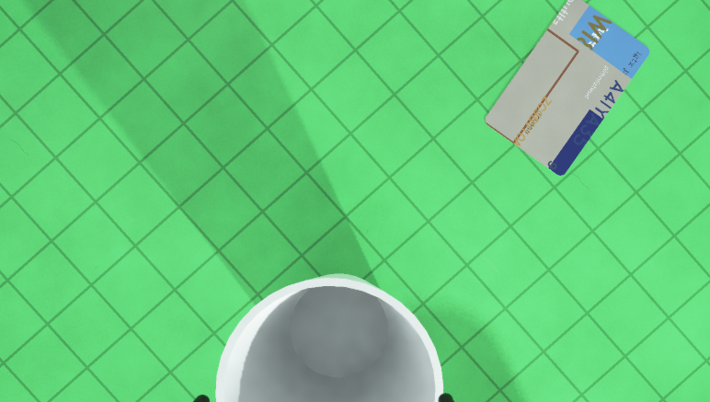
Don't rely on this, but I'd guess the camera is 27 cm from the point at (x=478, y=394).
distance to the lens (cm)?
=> It's 31.9 cm away.
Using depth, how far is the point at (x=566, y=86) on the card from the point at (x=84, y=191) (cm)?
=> Somewhere around 27.2 cm.
